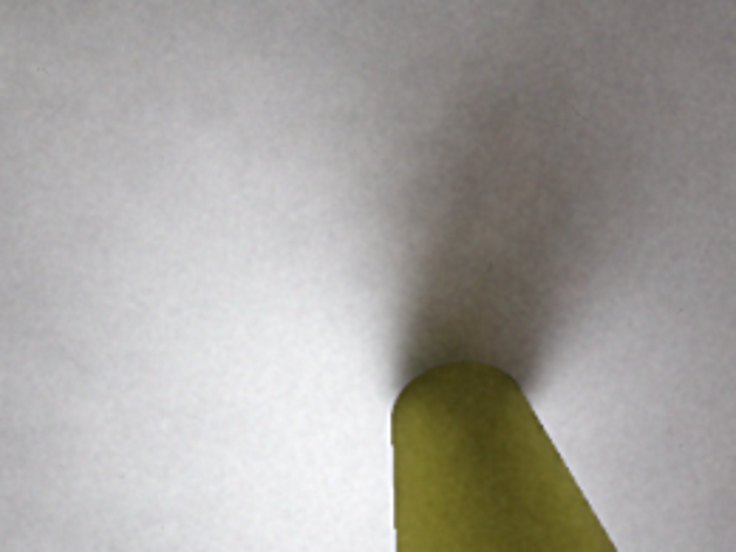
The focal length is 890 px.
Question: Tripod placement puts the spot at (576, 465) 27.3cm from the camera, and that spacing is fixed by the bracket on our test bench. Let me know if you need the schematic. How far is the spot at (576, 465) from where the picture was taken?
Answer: 27.3cm

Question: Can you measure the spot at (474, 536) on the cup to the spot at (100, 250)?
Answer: 11.1cm

